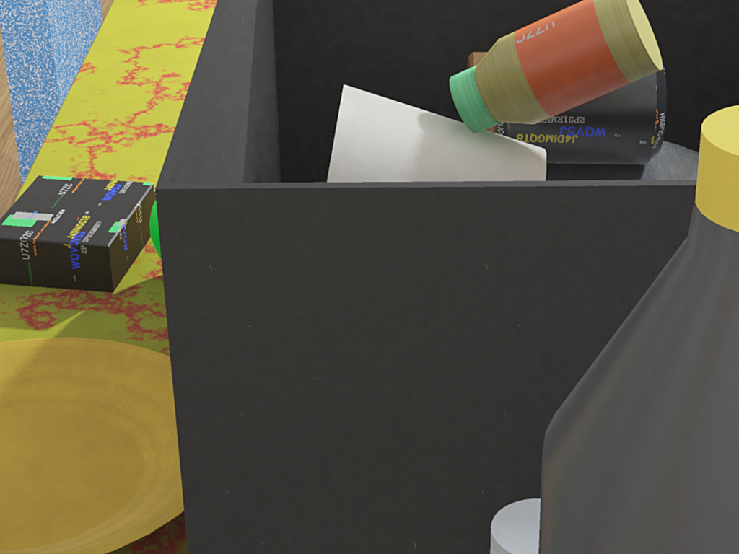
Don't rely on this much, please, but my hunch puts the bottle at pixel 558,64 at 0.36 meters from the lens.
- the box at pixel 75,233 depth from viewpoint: 0.91 meters
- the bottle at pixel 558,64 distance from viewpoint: 0.74 meters
